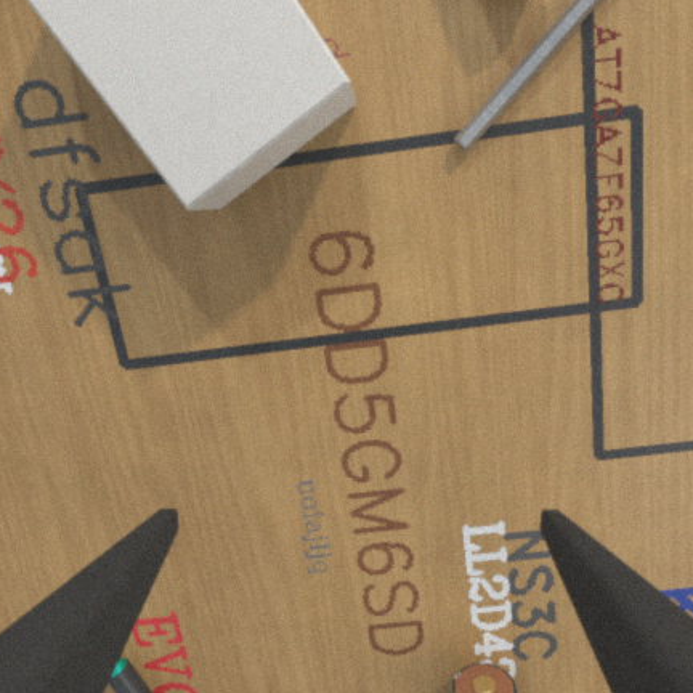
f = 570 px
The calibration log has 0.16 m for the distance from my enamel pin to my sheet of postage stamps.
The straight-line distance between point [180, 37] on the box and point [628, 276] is 0.128 m.
